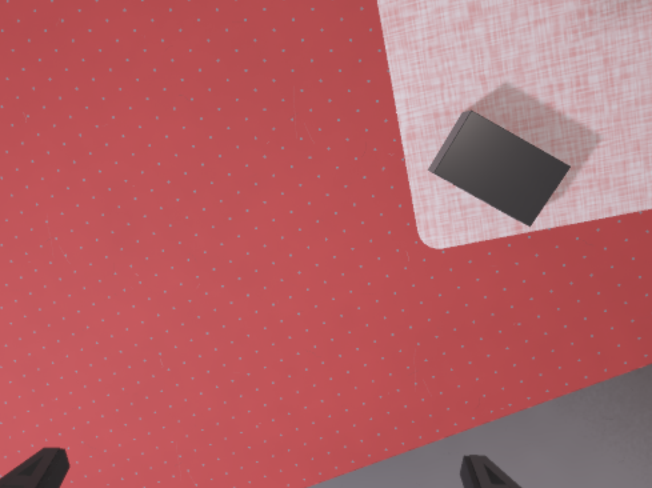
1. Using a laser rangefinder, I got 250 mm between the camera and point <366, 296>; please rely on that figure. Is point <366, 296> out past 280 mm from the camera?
no
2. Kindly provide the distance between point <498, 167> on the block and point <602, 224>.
63 mm
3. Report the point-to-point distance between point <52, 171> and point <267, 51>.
122 mm
